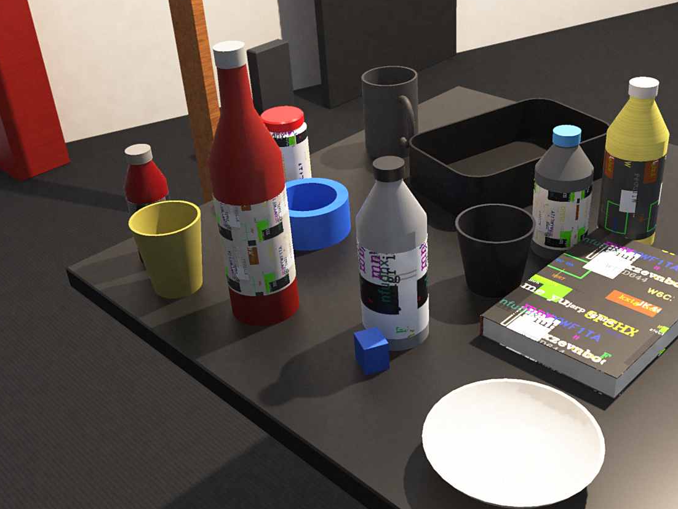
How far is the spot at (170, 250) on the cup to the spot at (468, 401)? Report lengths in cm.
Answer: ~37.6 centimetres
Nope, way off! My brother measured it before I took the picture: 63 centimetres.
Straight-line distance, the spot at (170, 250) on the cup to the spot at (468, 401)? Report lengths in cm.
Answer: 63 centimetres
